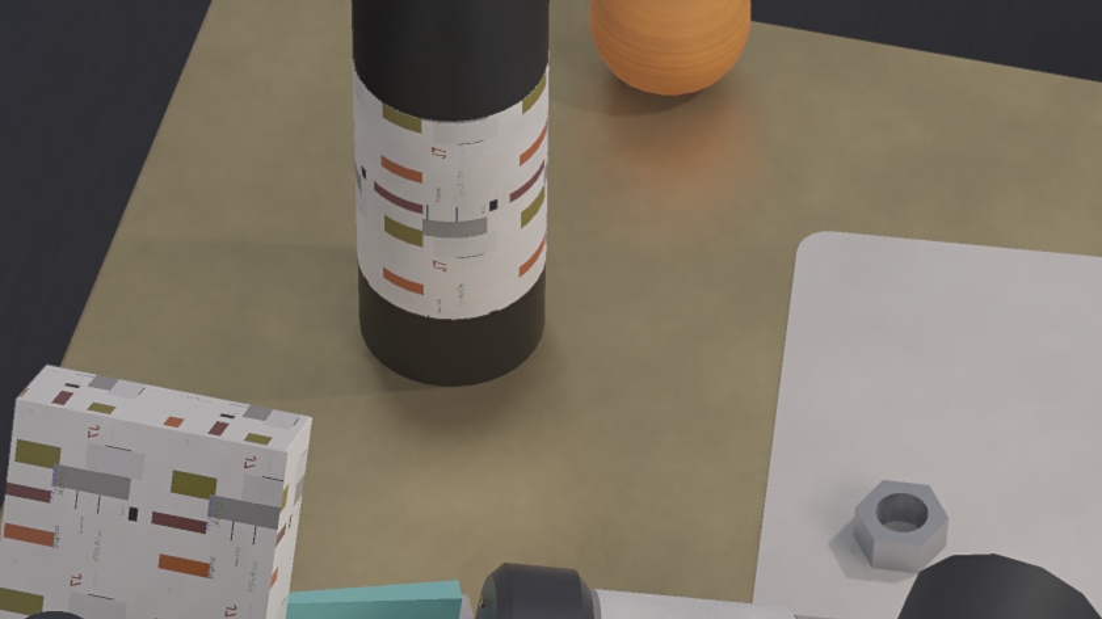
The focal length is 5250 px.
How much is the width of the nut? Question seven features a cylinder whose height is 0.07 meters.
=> 0.04 meters
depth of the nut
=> 2.07 meters
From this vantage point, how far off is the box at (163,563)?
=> 1.81 meters
